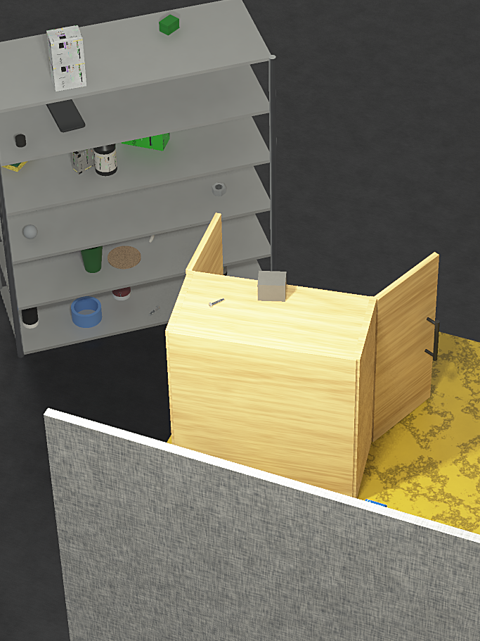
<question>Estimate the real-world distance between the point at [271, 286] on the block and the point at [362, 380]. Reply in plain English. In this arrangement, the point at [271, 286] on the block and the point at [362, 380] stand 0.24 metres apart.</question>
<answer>The answer is 0.24 metres.</answer>
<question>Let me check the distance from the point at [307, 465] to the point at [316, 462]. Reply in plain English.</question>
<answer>I get 0.02 metres.</answer>
